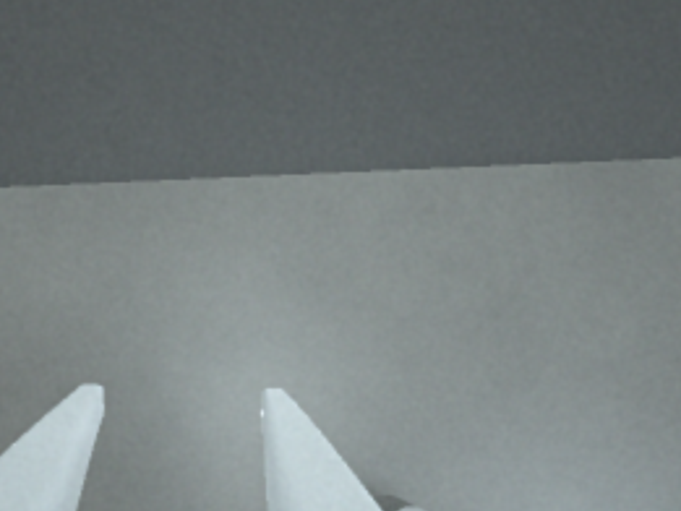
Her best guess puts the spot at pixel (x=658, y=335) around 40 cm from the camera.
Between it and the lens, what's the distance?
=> 39 cm
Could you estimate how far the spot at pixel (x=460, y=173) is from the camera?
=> 37.7 cm
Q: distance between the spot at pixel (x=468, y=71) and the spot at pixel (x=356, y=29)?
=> 6.8 cm
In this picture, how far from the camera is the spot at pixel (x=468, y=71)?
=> 39.3 cm
